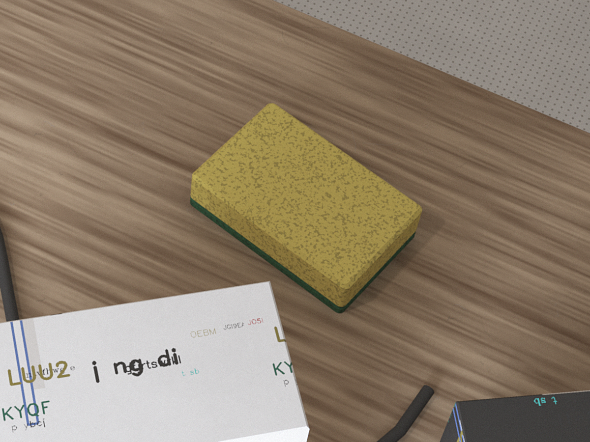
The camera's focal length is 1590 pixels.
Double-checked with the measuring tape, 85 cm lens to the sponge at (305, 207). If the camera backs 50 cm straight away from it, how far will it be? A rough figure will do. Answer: 135 cm
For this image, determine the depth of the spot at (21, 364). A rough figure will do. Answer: about 57 cm
